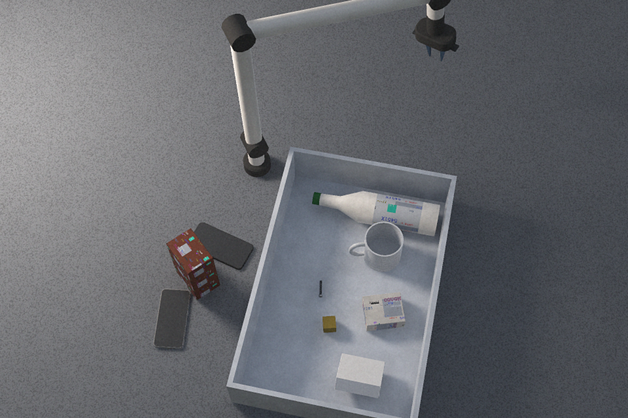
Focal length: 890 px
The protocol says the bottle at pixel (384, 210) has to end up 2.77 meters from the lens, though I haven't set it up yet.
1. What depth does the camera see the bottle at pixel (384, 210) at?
2.08 meters
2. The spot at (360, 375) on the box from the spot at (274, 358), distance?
0.21 meters
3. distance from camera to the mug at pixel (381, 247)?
2.11 meters
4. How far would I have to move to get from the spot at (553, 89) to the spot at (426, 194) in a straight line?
0.49 meters
